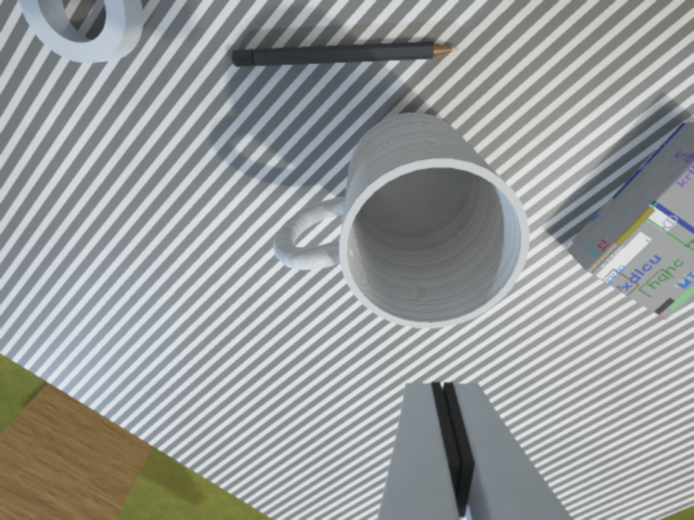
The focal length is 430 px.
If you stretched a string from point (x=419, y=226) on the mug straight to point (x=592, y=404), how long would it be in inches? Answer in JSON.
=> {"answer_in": 8.1}
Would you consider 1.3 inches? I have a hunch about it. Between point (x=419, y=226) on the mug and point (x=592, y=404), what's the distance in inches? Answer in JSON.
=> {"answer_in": 8.1}
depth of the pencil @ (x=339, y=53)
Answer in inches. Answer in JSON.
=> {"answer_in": 8.6}
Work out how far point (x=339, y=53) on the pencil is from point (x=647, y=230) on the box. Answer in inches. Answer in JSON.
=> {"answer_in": 7.4}
